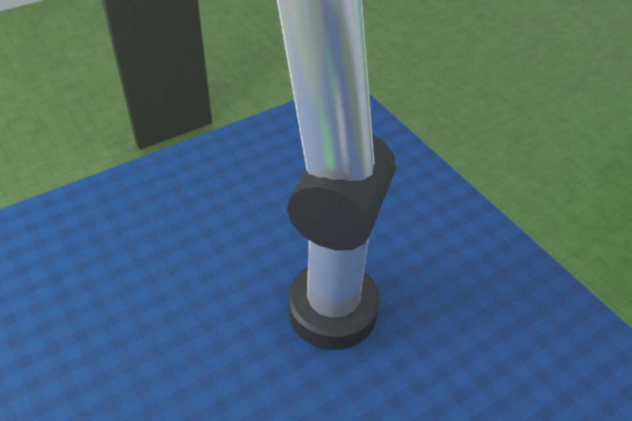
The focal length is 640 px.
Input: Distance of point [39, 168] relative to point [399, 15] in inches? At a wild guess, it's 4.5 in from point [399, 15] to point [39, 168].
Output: 66.9
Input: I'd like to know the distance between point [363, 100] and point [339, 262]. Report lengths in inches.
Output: 7
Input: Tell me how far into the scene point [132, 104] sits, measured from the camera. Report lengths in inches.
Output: 83
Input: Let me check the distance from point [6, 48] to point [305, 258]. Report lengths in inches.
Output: 94.1
